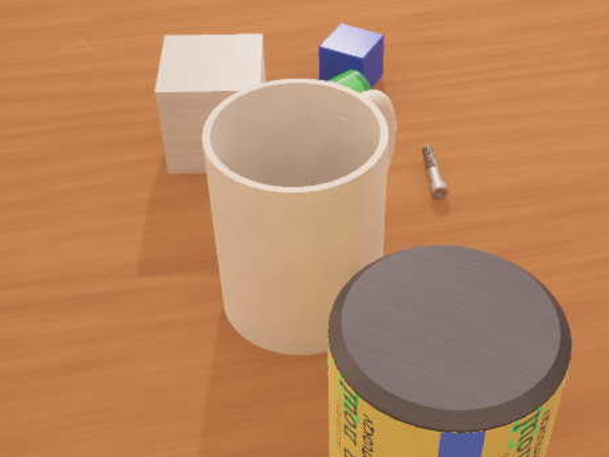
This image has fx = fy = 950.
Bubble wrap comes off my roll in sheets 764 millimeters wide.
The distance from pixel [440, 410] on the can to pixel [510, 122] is 309 millimeters.
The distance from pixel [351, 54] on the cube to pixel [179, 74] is 107 millimeters.
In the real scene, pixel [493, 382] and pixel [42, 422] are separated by 210 millimeters, point to point.
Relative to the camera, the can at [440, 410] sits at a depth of 261 millimeters.
